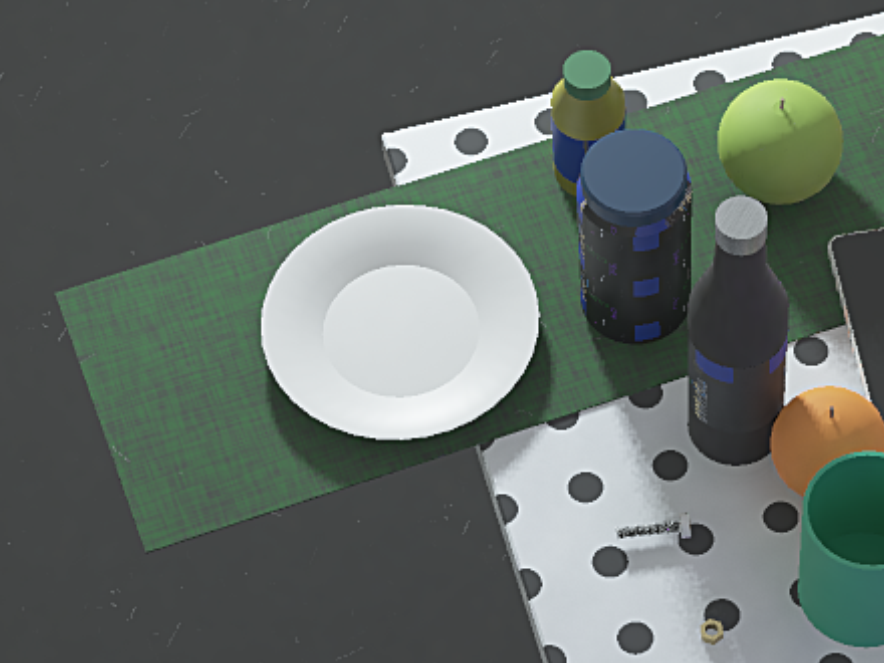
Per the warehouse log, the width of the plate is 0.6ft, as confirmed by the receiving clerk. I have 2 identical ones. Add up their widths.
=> 1.2ft
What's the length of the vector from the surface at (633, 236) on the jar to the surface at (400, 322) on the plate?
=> approx. 0.7ft
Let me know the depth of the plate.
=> approx. 8.1ft
